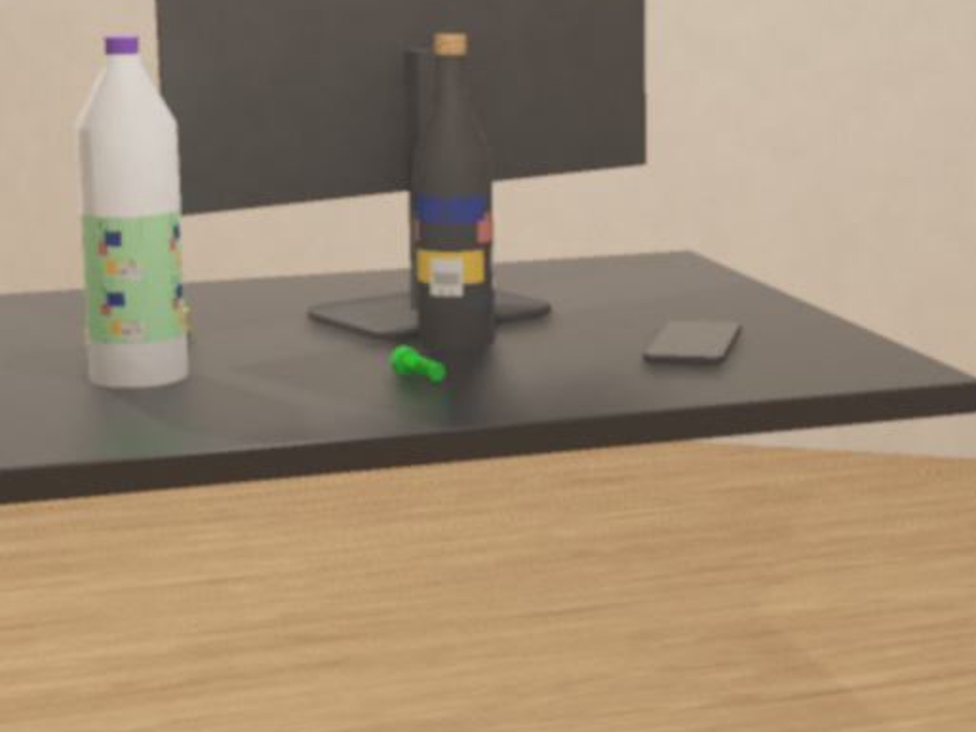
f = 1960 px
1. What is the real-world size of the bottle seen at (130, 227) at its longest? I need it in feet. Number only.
1
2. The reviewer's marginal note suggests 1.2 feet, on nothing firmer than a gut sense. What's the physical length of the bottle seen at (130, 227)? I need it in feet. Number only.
1
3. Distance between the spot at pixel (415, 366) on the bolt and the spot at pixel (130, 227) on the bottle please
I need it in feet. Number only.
0.9
